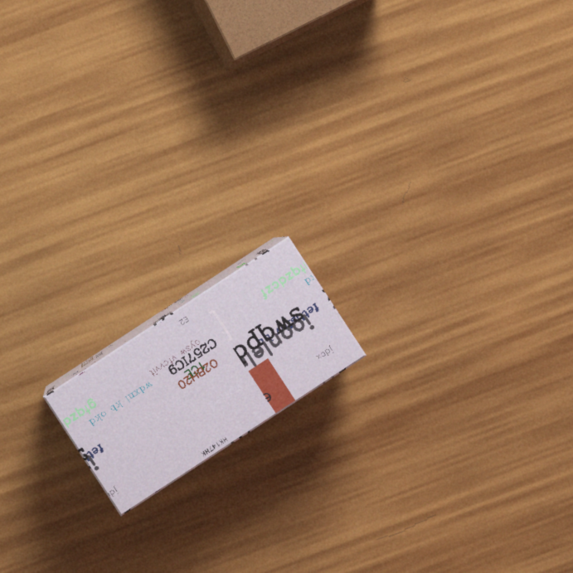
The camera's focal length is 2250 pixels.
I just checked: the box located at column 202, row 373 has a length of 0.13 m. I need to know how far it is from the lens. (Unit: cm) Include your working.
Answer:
Actual size ≈ 13.0 cm (given)
Edges: (80, 453), (325, 292)
Size in pixels = √((325 - 80)² + (453 - 292)²) = 293 px
Distance = focal length · actual size / size in pixels = 2250 · 13.0 / 293 = 99.8 cm
